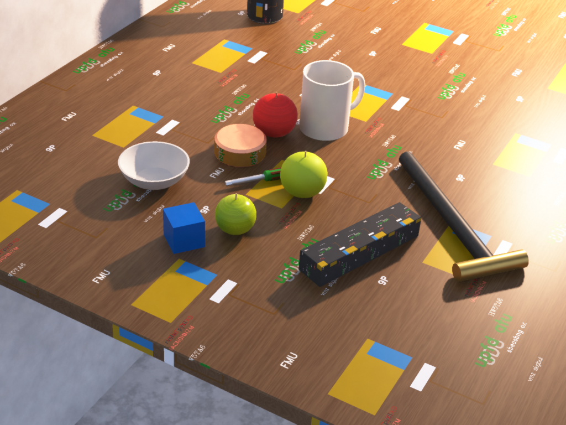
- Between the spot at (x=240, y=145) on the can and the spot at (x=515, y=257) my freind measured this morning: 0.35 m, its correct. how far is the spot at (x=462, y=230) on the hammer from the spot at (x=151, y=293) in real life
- 0.35 m
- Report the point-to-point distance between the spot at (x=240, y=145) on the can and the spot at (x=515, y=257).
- 0.35 m
